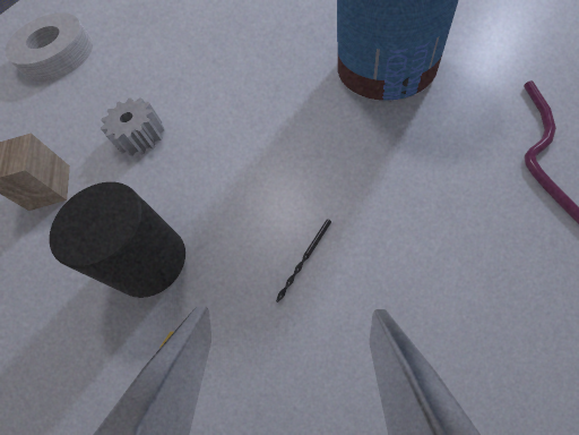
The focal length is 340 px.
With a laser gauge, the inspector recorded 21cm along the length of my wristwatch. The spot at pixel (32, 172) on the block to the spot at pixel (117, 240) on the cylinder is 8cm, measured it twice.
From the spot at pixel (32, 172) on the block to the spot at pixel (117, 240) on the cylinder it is 8cm.
